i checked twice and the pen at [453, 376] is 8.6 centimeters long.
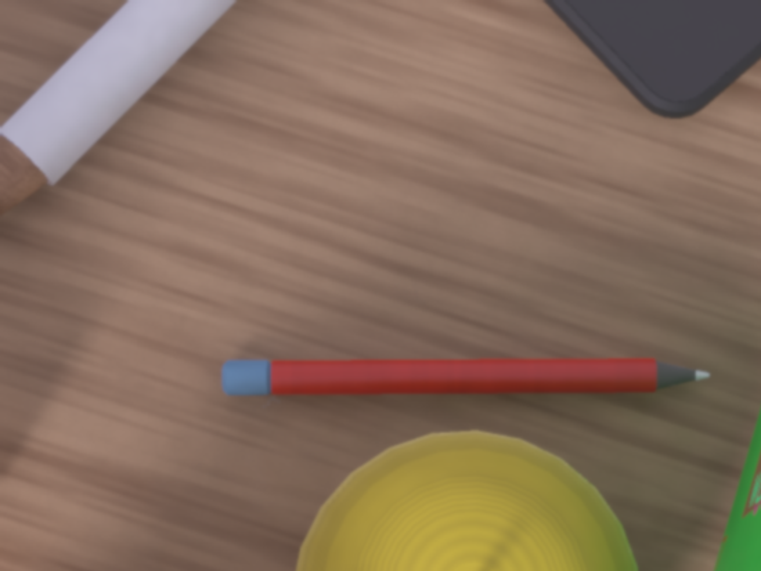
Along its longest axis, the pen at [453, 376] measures 8.6 centimeters.
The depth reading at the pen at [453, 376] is 37.4 centimeters.
